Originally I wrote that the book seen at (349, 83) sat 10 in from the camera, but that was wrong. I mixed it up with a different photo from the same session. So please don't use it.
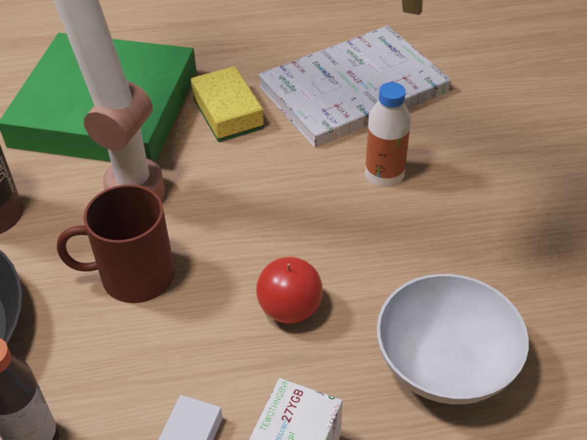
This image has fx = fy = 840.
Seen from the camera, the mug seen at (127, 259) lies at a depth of 34.1 in.
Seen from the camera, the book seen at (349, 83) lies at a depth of 44.9 in.
